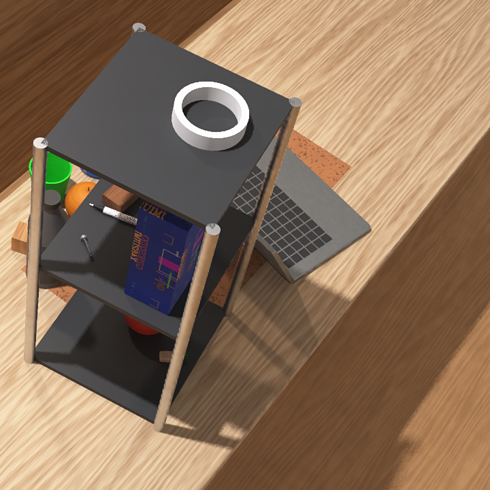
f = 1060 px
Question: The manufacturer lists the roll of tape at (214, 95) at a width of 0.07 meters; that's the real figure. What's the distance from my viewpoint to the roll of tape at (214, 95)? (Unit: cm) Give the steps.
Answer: Actual size ≈ 7.0 cm (your figure)
Opposite edges: (173, 108), (246, 124)
Size in pixels = √((246 − 173)² + (124 − 108)²) = 75 px
Distance = focal length × actual size / size in pixels = 1060 × 7.0 / 75 = 98.9 cm
